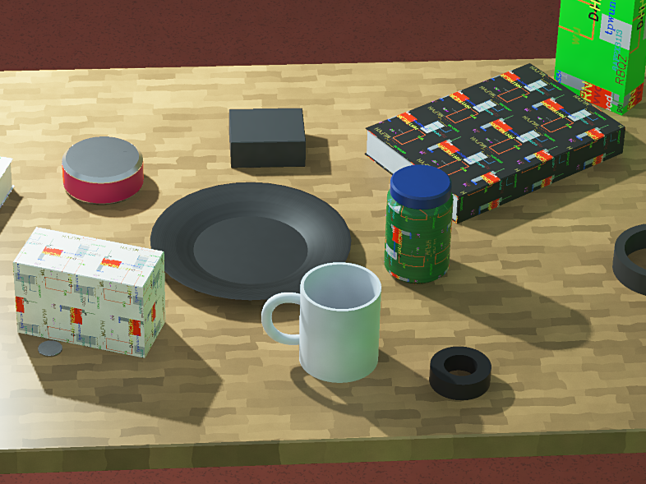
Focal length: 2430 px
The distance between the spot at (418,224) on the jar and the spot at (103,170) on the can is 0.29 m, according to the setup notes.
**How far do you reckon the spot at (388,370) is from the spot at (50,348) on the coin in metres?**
Approx. 0.27 m.

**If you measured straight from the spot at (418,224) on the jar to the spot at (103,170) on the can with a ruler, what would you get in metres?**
0.29 m.

